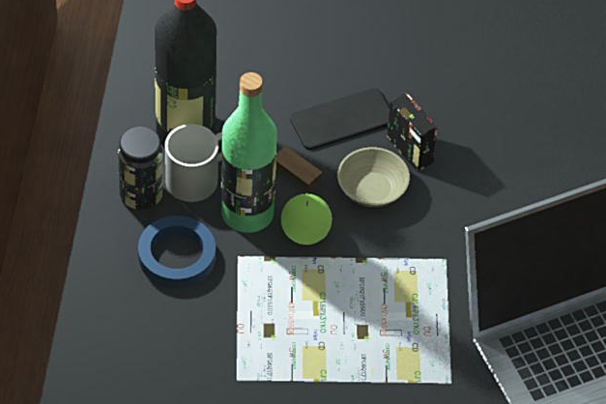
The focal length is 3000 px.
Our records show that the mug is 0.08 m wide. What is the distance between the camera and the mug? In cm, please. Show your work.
Real size ≈ 8.0 cm (from the question)
Edge pixels: (165, 163), (216, 163)
Apparent size = 216 - 165 = 51 px
Distance from the camera = focal length × real size / apparent size = 3000 × 8.0 / 51 = 470.6 cm
